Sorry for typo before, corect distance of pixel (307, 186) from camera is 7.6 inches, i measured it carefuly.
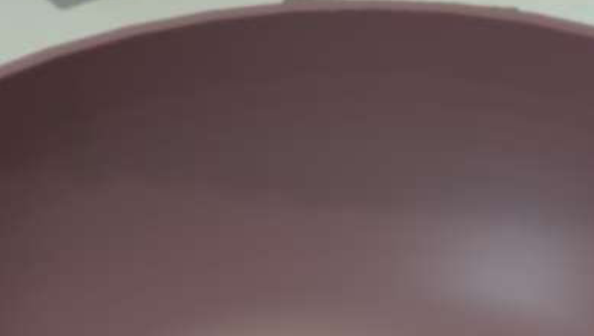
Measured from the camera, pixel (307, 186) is 7.6 inches away.
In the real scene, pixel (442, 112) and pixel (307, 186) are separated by 0.6 inches, point to point.
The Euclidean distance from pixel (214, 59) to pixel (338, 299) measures 1.1 inches.
